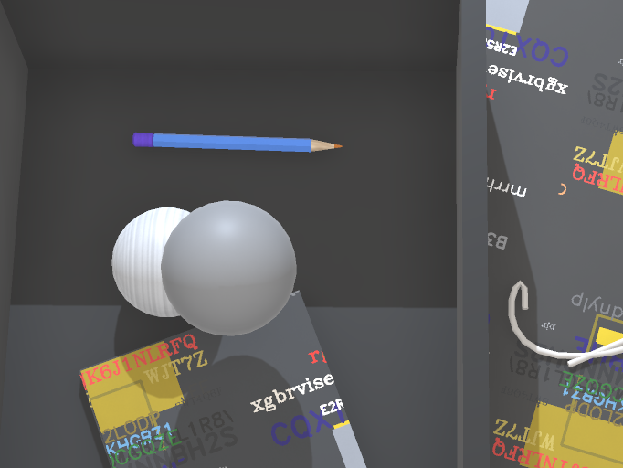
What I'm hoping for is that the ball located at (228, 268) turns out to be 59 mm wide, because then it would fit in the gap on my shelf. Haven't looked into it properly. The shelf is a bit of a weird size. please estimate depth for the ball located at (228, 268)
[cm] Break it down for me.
True size ~ 6.5 cm
Opposite edges: (169, 238), (288, 297)
Apparent size = sqrt((288 - 169)**2 + (297 - 238)**2) = 133 px
Focal length ~ 2160 px
Depth = focal length * true size / apparent size = 2160 * 6.5 / 133 = 105.6 cm
